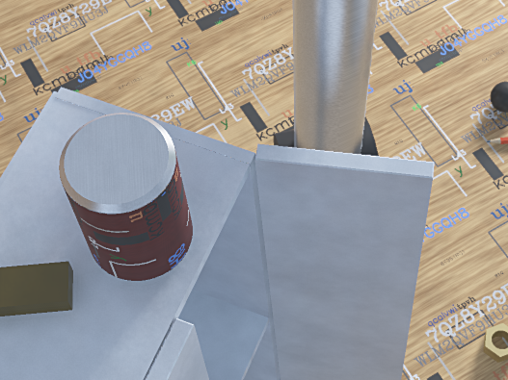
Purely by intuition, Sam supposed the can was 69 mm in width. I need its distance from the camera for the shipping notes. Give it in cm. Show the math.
Actual size ≈ 7.0 cm
Opposite edges: (75, 214), (181, 179)
Size in pixels = √((181 - 75)² + (214 - 179)²) = 112 px
Focal length ≈ 1120 px
Distance = focal length · actual size / size in pixels = 1120 · 7.0 / 112 = 70.0 cm
